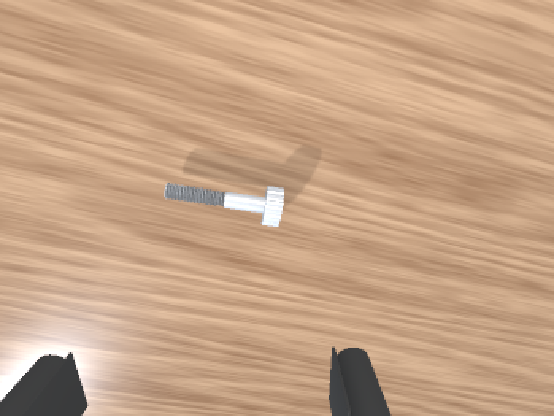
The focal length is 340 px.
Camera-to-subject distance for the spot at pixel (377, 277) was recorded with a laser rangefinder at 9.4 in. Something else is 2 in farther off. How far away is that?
11.4 in.
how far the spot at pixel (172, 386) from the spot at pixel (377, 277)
7.2 in.
